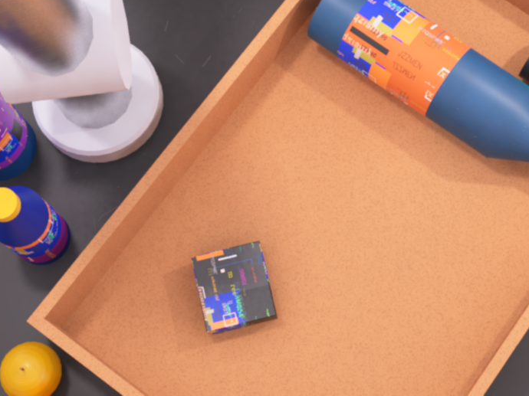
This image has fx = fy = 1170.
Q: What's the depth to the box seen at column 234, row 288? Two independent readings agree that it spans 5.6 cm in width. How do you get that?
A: True span ≈ 5.6 cm, as given
Edge pixels: (200, 296), (268, 280)
Span in pixels = √((268 - 200)² + (296 - 280)²) = 70 px
Distance from the camera = focal length · true span / span in pixels = 1170 · 5.6 / 70 = 93.6 cm
